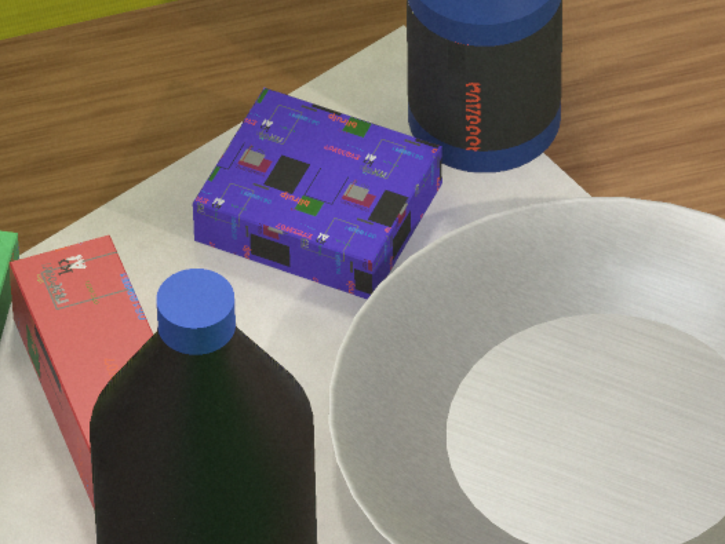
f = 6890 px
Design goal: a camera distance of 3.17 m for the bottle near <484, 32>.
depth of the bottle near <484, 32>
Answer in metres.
That's 3.02 m.
